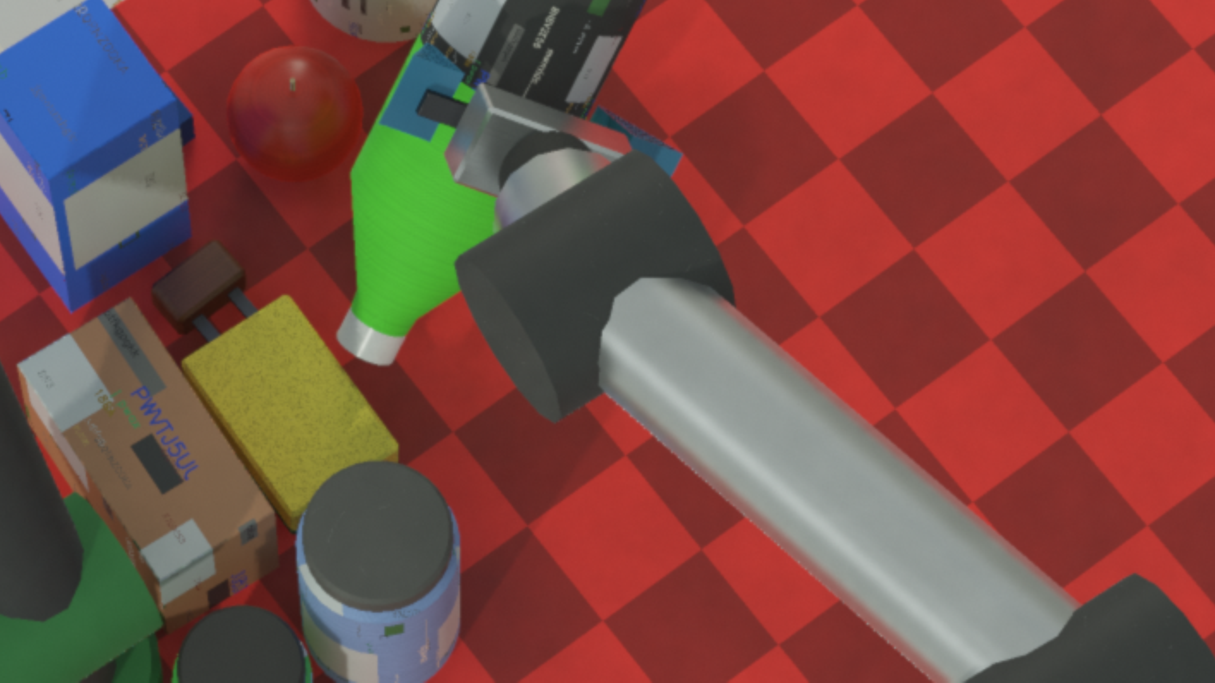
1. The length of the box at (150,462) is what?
0.15 meters
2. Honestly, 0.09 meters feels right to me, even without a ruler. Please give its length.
0.15 meters
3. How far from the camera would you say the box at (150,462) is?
2.63 meters
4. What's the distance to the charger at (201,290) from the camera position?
2.73 meters
